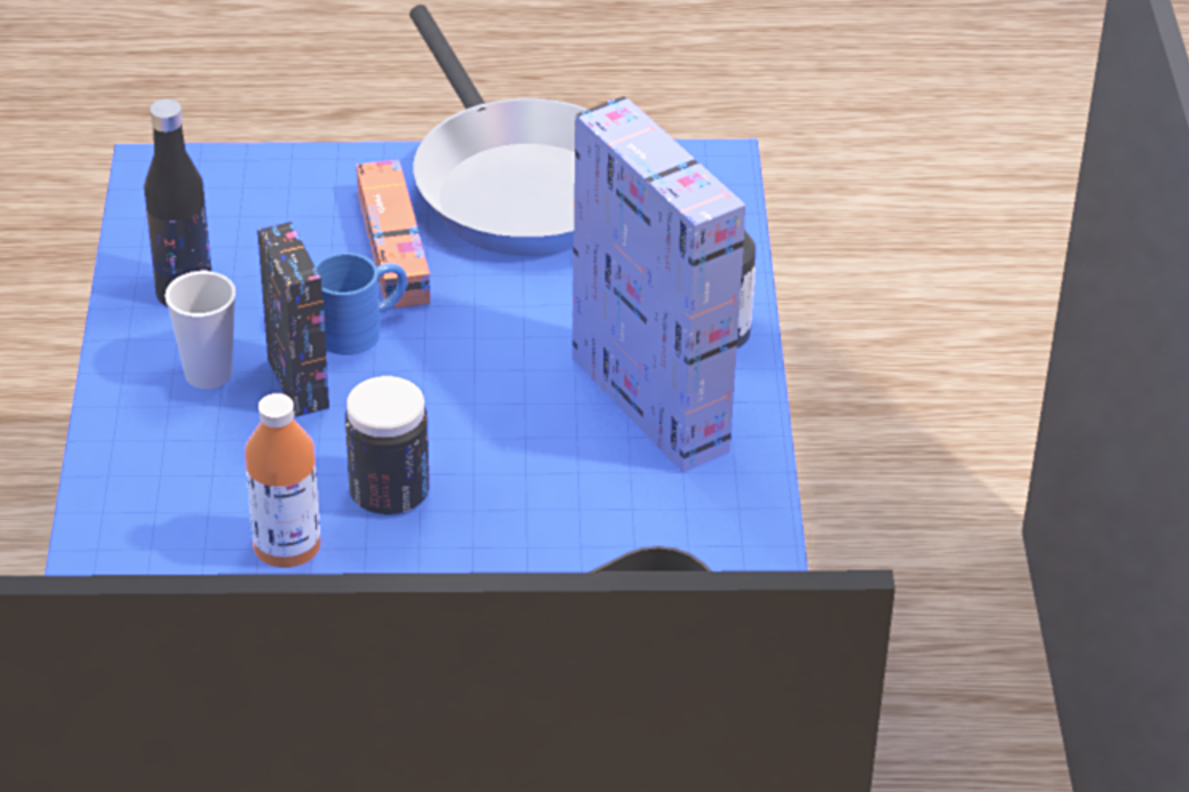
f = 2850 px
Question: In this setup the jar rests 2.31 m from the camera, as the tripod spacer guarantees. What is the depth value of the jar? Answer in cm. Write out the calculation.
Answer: Distance ≈ 231.0 cm (as stated)
There's nothing to calculate: the depth is 231.0 cm.
